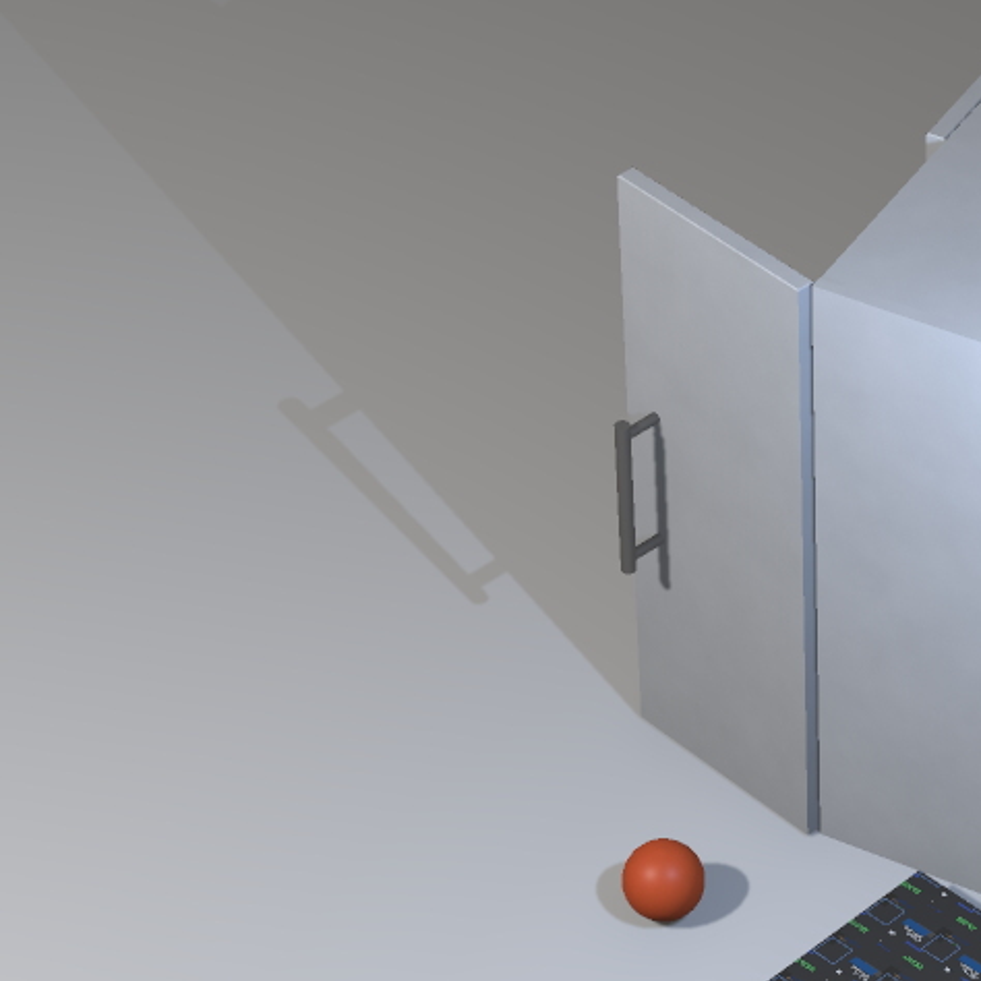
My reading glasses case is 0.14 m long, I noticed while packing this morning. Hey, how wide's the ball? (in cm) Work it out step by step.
Distance from the camera ≈ 376.1 cm
Edges: (623, 880), (704, 880)
Span in pixels = 704 - 623 = 81 px
Focal length ≈ 5570 px
Physical span = distance from the camera · span in pixels / focal length = 376.1 · 81 / 5570 = 5.5 cm
